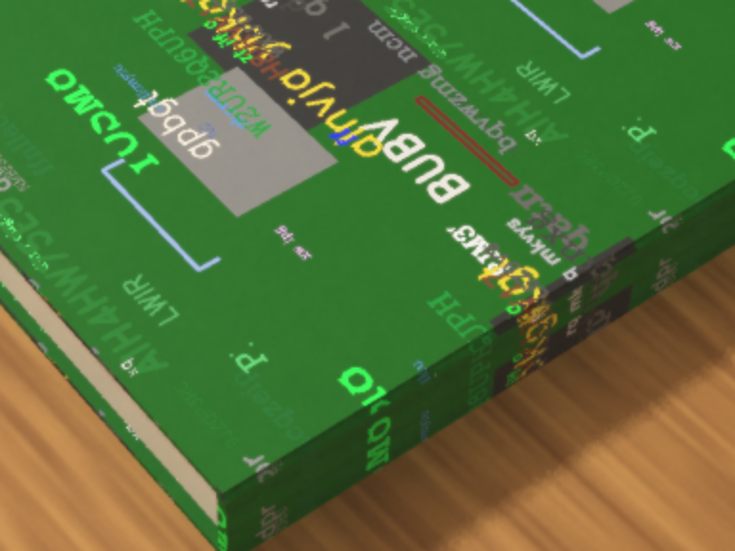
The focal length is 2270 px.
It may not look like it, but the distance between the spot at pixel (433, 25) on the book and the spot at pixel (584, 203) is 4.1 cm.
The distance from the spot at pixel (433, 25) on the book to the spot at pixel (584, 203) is 4.1 cm.
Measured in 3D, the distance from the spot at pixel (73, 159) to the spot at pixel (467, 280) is 5.8 cm.
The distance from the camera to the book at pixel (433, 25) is 33.7 cm.
